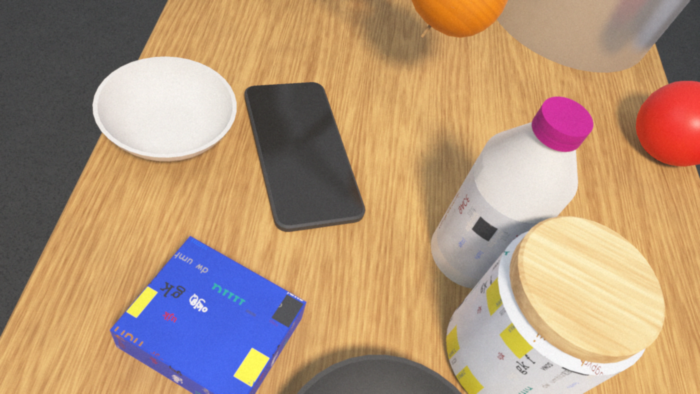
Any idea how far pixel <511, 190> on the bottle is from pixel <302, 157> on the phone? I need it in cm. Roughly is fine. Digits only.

18

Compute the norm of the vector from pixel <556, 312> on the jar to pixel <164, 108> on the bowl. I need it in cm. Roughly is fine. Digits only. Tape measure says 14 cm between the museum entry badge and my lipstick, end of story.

33

